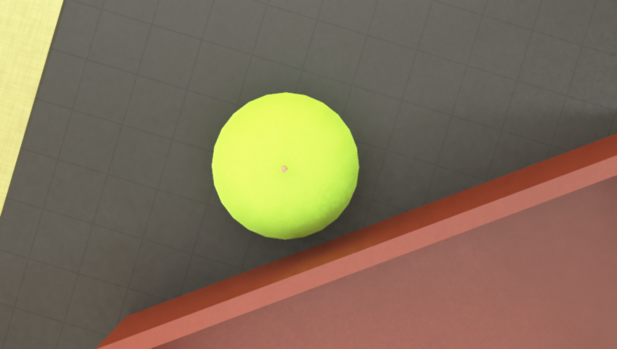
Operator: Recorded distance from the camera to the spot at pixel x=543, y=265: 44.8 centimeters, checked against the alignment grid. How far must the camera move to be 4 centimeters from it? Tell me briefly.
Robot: Going by the figure you gave, it's 40.8 centimeters.
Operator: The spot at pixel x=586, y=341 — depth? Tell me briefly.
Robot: The depth is 44.9 centimeters.
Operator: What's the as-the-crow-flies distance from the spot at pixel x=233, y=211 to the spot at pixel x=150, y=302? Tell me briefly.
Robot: It comes to 6.5 centimeters.
